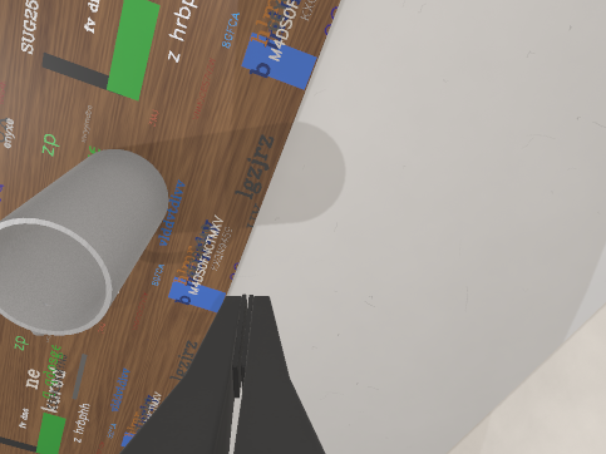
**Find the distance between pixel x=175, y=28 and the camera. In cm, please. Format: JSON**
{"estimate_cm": 26.7}

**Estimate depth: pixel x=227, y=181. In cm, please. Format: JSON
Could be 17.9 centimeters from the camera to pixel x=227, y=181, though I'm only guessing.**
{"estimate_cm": 31.6}

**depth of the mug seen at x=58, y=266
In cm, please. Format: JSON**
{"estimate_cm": 27.2}

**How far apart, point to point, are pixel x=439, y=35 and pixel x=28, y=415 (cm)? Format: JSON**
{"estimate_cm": 49.7}

